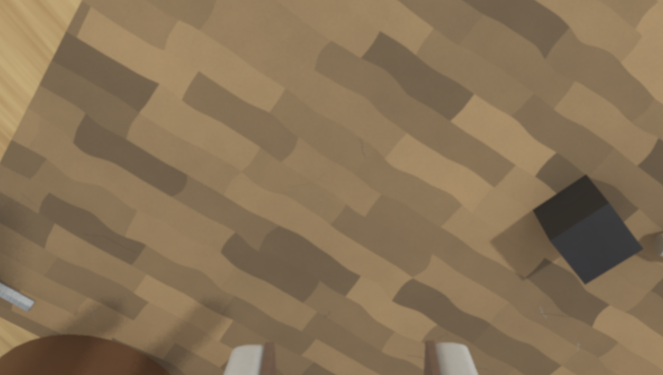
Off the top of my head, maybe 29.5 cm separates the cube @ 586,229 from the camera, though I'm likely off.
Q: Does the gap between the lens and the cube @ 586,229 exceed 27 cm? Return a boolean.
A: false
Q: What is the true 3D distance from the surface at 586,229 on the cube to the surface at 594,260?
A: approximately 1.3 cm
